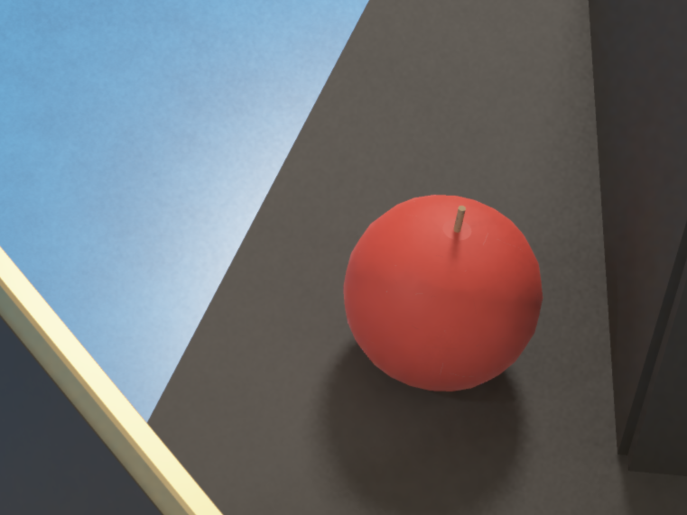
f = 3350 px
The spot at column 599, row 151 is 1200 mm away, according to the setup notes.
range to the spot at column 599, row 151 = 1200 mm.
